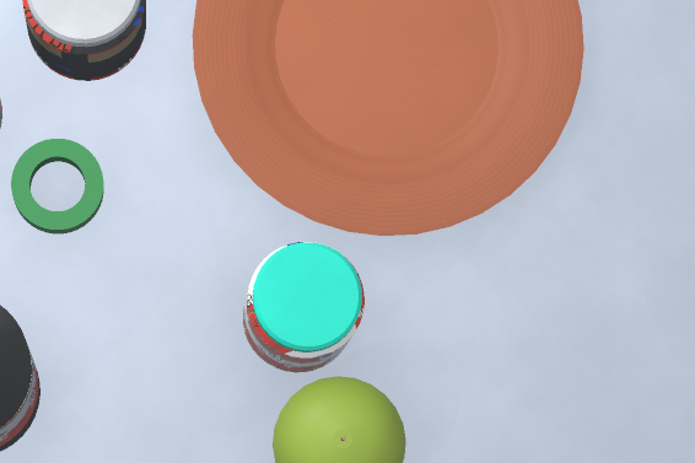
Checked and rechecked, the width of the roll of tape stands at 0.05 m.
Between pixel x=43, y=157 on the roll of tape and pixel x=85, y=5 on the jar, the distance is 0.11 m.
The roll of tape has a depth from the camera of 1.79 m.
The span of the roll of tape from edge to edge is 0.05 m.
